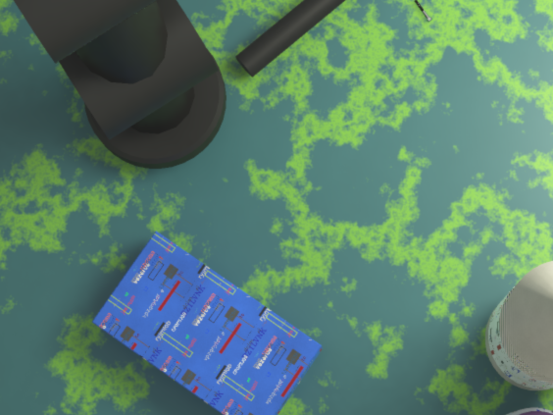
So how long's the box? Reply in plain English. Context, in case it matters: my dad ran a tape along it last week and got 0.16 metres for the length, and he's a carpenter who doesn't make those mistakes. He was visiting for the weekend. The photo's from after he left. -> It's 0.16 metres long.
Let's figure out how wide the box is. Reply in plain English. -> 0.09 metres wide.
